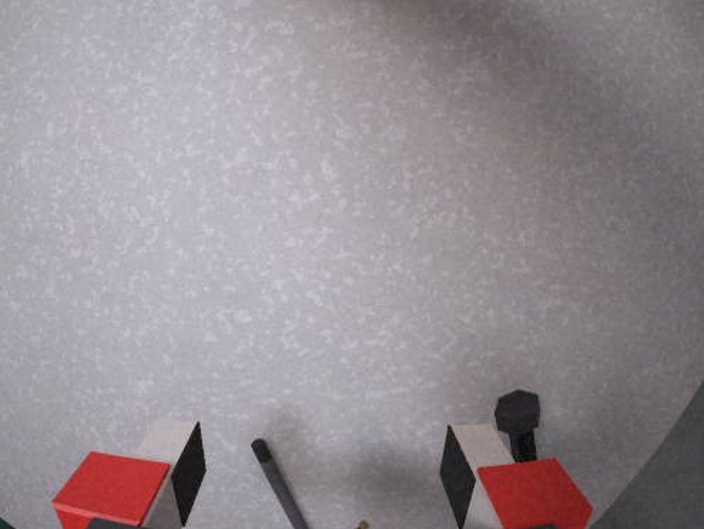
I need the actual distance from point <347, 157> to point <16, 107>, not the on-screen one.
Estimated: 202 millimetres.
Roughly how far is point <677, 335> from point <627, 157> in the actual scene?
That's roughly 134 millimetres.
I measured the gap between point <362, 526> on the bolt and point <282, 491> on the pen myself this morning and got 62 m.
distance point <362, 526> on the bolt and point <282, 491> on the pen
That 62 m doesn't fit this picture. I'd estimate 62 millimetres.
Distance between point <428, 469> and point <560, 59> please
That's roughly 258 millimetres.
